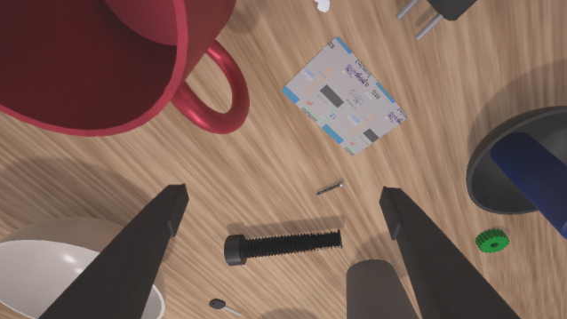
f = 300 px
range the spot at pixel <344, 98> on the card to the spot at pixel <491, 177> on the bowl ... 15.2 centimeters.
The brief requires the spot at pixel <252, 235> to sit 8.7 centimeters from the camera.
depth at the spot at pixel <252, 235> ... 31.9 centimeters.
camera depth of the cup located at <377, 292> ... 30.3 centimeters.
